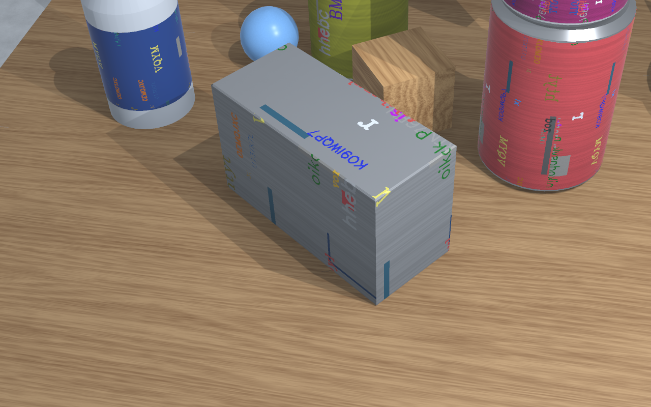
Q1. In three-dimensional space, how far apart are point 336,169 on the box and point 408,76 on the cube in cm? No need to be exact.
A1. 12 centimetres

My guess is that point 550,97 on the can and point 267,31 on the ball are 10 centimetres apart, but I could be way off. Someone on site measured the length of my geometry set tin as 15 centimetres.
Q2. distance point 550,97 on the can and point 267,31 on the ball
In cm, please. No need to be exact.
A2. 21 centimetres

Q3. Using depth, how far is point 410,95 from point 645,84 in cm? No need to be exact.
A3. 17 centimetres

